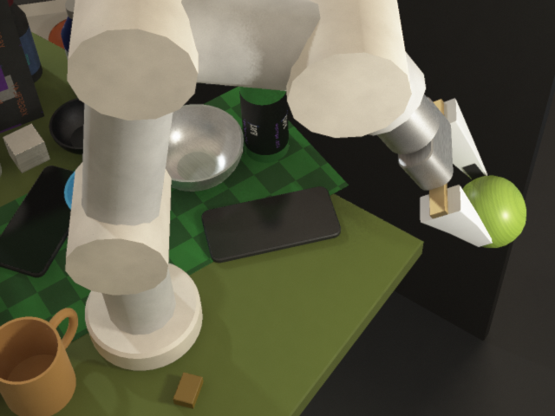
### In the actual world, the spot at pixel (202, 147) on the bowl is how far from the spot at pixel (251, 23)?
About 52.7 centimetres

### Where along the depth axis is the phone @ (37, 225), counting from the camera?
About 121.4 centimetres

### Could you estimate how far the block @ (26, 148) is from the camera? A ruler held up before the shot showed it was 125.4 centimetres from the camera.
125.4 centimetres

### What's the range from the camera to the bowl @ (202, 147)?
About 128.4 centimetres

